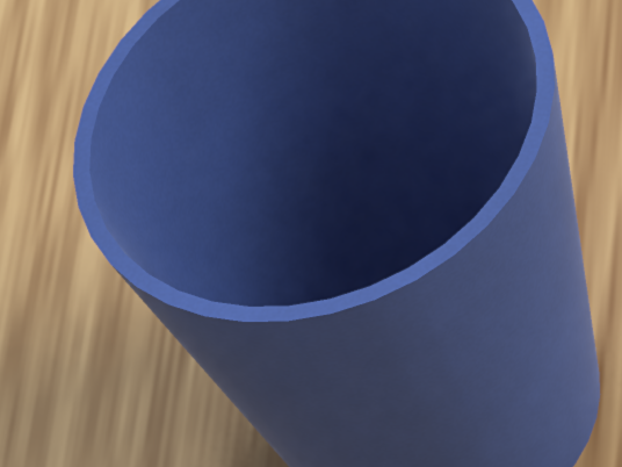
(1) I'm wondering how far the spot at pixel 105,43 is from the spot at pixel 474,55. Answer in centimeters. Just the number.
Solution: 13.9
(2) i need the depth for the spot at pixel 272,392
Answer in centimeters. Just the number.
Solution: 62.9
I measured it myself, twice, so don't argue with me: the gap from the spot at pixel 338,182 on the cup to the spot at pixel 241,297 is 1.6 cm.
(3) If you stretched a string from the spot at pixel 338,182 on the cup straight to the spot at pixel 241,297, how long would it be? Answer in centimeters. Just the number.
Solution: 1.6
